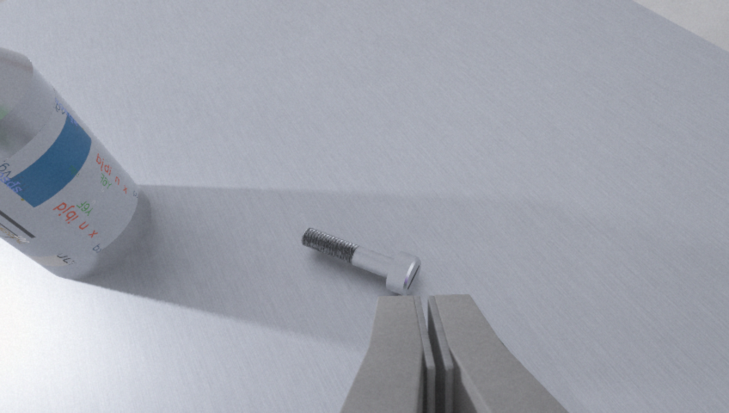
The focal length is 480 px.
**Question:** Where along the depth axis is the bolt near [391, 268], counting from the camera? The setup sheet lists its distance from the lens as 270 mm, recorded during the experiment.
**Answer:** Measured from the camera, the bolt near [391, 268] is 270 mm away.

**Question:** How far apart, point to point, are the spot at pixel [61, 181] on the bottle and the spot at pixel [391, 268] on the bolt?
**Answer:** From the spot at pixel [61, 181] on the bottle to the spot at pixel [391, 268] on the bolt it is 192 mm.

